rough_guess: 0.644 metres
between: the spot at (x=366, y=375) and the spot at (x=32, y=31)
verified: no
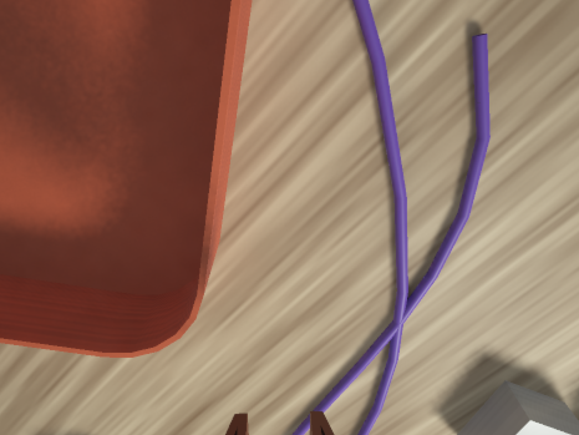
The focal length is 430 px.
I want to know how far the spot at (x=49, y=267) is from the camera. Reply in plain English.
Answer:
The distance between the lens and the spot at (x=49, y=267) is 0.171 metres.
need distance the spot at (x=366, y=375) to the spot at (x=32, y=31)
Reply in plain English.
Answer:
A straight line from the spot at (x=366, y=375) to the spot at (x=32, y=31) would be 0.185 metres long.
